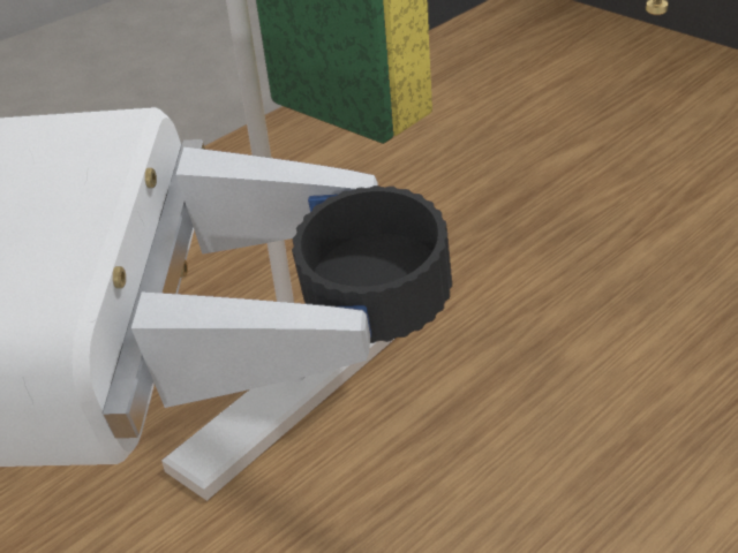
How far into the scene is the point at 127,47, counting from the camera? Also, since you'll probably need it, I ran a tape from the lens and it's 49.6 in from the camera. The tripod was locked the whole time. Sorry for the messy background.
49.6 in
